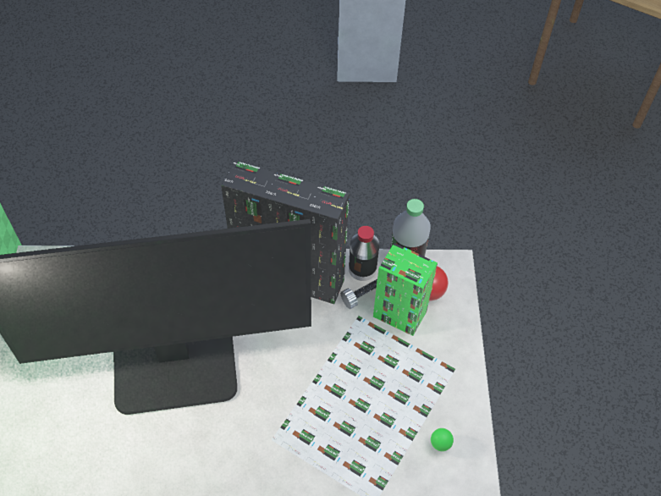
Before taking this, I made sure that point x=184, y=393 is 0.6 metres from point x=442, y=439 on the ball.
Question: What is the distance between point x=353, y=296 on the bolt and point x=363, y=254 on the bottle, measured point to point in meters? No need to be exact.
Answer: I get 0.1 metres.

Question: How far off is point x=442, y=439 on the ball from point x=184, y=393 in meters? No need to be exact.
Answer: Straight line: 0.6 metres.

